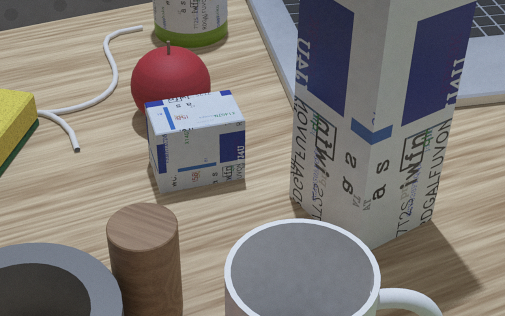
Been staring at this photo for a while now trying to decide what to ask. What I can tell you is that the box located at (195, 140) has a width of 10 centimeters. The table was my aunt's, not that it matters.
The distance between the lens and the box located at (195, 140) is 75 centimeters.
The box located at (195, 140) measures 10 centimeters across.
